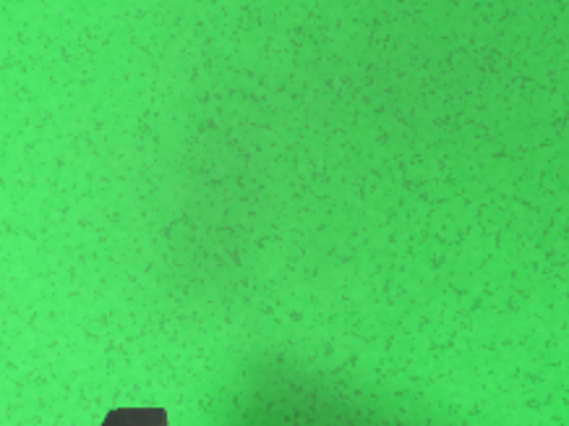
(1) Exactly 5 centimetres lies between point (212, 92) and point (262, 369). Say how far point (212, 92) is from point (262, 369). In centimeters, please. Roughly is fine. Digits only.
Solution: 5
